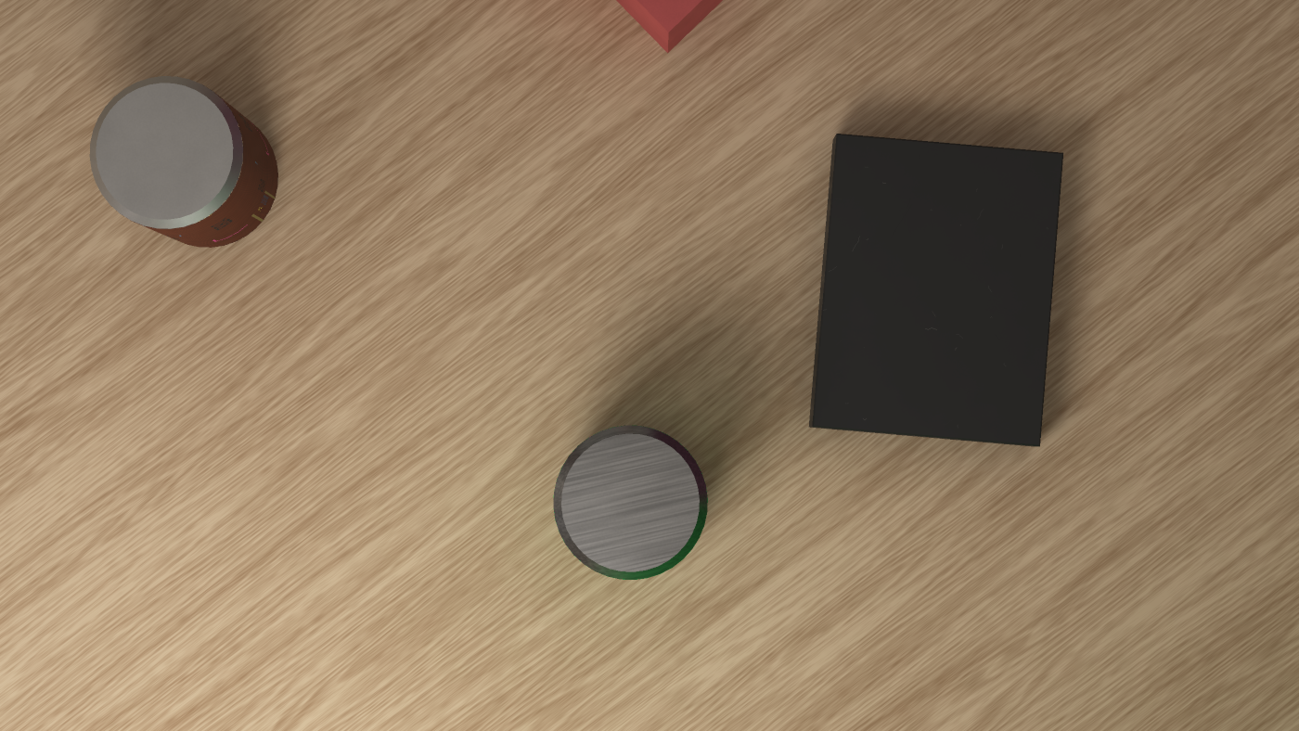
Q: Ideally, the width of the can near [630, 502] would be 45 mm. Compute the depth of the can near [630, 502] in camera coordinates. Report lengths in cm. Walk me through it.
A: Actual size ≈ 7.3 cm
Edges: (553, 502), (707, 502)
Apparent size = 707 - 553 = 154 px
Focal length ≈ 2240 px
Distance from the camera = focal length * actual size / apparent size = 2240 * 7.3 / 154 = 106.2 cm
